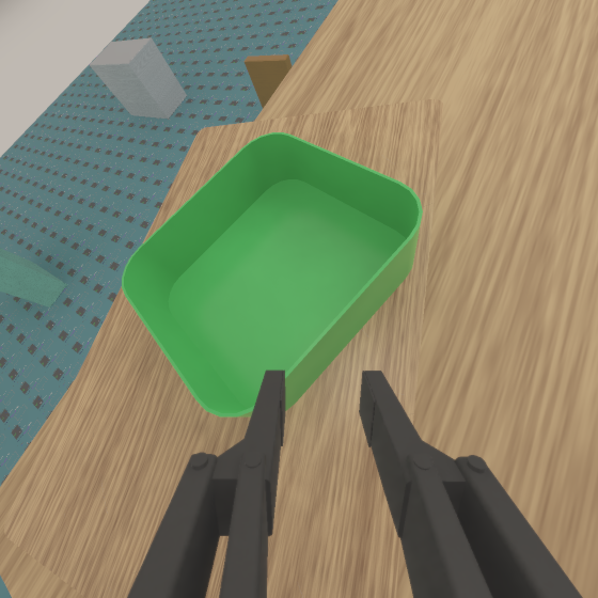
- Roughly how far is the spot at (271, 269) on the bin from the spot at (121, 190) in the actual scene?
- about 2379mm
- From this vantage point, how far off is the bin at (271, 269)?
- about 290mm
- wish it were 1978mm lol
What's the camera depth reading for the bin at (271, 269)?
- about 290mm
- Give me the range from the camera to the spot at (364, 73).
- about 379mm
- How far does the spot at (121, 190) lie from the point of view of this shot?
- about 2085mm
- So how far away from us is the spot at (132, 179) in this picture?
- about 2096mm
